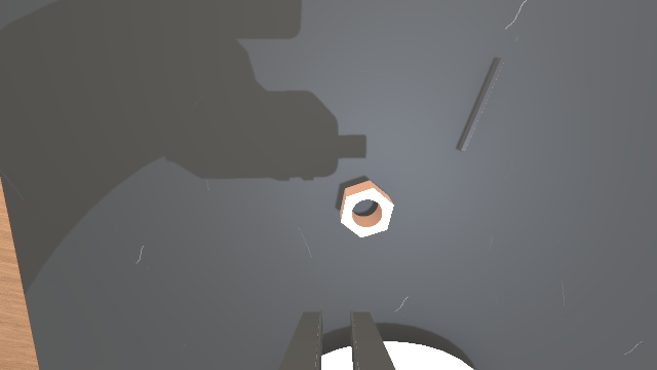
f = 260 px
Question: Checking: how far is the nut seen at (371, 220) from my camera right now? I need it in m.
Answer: 0.184

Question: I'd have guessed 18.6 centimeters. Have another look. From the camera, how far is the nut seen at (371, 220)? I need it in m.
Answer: 0.184

